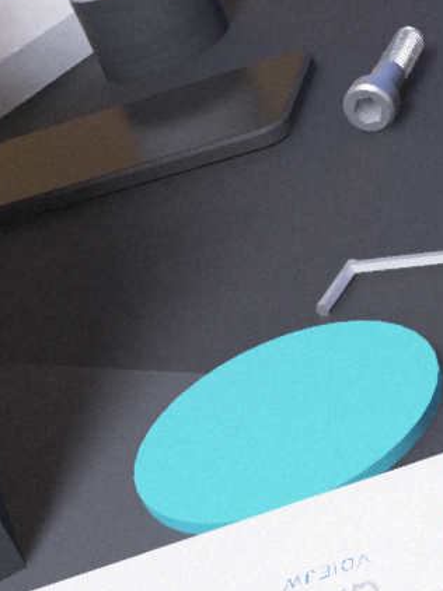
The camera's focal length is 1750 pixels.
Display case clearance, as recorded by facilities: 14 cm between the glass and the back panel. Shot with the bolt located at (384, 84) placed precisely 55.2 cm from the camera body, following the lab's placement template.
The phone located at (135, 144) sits 61.6 cm from the camera.
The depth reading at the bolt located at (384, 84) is 55.2 cm.
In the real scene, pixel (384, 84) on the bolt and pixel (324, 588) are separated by 27.7 cm, point to point.
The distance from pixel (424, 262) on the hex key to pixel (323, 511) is 15.3 cm.
